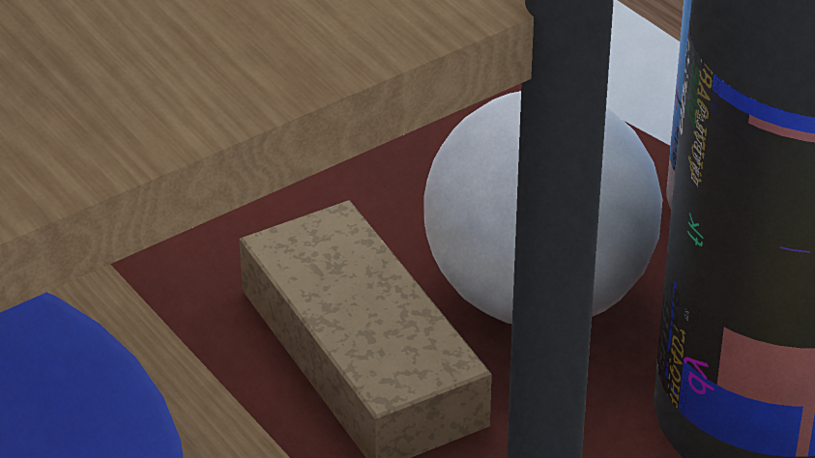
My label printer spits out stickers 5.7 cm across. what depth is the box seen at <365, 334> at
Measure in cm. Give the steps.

Real span ≈ 4.0 cm
Opposite edges: (306, 375), (422, 289)
Span in pixels = sqrt((422 - 306)^2 + (375 - 289)^2) = 144 px
Focal length ≈ 2450 px
Distance = focal length * real span / span in pixels = 2450 * 4.0 / 144 = 68.1 cm
